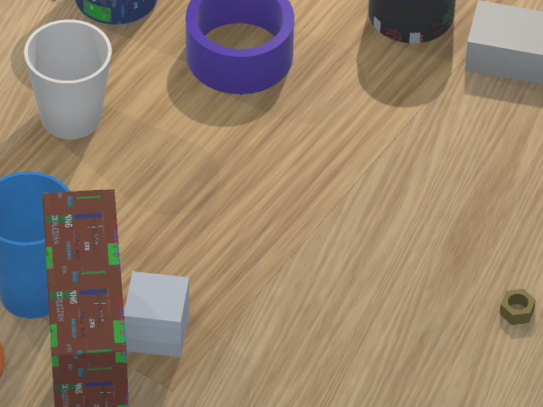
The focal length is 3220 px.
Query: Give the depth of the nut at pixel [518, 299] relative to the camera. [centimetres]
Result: 265
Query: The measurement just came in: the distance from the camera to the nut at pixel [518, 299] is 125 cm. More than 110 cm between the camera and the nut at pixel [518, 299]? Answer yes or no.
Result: yes
